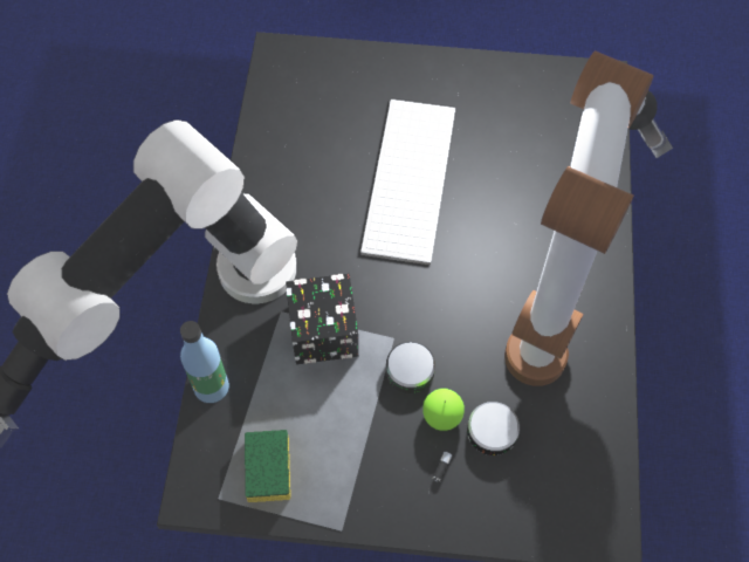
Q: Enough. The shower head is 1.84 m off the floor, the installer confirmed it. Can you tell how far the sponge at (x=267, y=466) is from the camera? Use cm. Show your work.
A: Actual size ≈ 11.3 cm
Edge pixels: (267, 431), (267, 500)
Size in the image = 500 − 431 = 69 px
Focal length ≈ 980 px
Distance from the camera = focal length × actual size / size in the image = 980 × 11.3 / 69 = 160.5 cm
